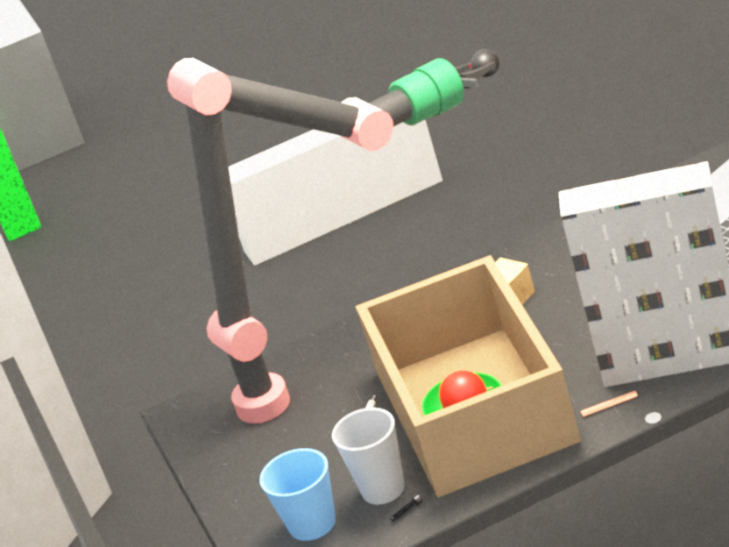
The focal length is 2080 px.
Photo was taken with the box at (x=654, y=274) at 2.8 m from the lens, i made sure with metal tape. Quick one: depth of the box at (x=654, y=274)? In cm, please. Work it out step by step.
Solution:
Distance: about 280.0 cm (as stated)
Answer: 280.0 cm
